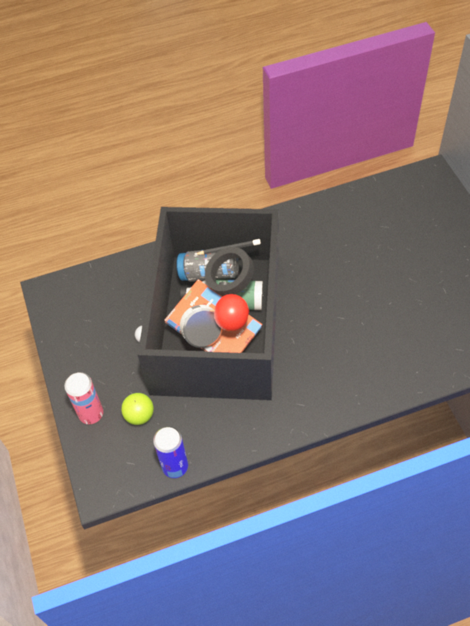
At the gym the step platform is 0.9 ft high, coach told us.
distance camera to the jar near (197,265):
5.7 ft
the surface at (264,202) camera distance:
9.9 ft
